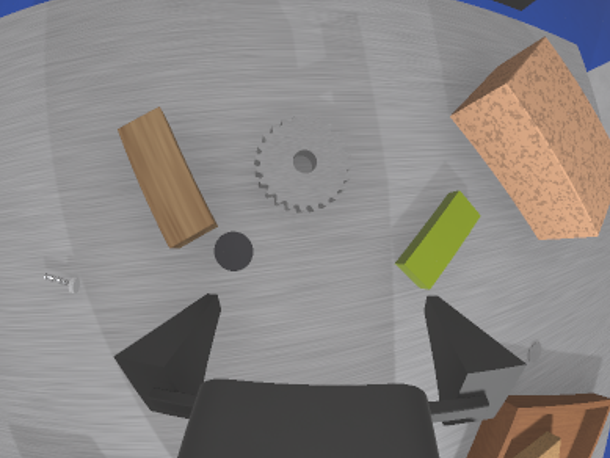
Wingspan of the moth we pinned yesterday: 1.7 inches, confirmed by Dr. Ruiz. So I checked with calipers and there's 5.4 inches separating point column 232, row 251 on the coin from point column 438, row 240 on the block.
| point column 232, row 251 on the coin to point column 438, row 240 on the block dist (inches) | 5.4 |
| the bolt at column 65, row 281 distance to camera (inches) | 6.9 |
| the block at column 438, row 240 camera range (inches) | 8.5 |
